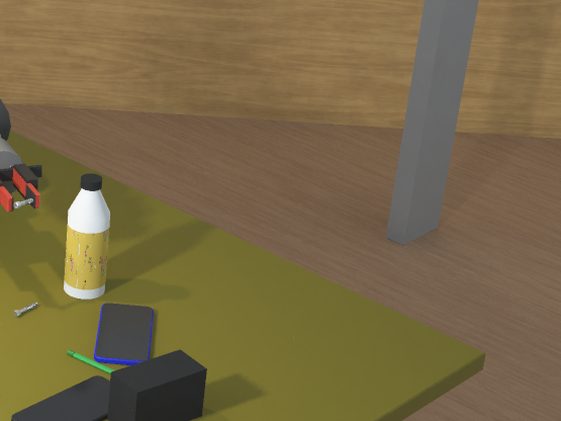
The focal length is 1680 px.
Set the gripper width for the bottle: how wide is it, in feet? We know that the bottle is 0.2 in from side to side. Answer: Roughly 0.2 feet. The 0.2 in figure must have the wrong number or unit.
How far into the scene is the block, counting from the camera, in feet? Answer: 6.8 feet
